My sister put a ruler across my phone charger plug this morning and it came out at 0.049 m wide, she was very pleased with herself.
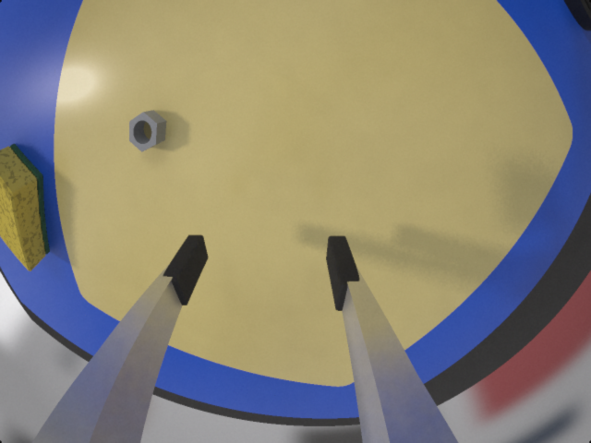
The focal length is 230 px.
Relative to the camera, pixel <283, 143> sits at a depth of 0.092 m.
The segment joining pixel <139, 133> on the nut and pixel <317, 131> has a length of 0.082 m.
